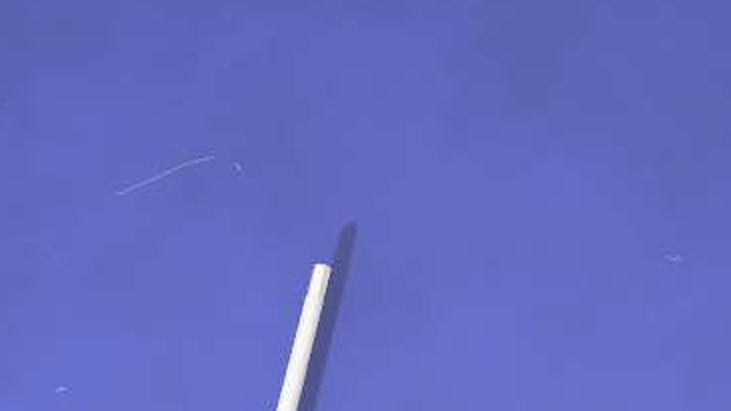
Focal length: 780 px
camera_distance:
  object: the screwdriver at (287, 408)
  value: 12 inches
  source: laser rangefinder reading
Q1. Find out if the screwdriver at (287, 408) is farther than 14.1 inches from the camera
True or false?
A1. false

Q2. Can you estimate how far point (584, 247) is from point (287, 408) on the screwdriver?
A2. about 5.4 inches

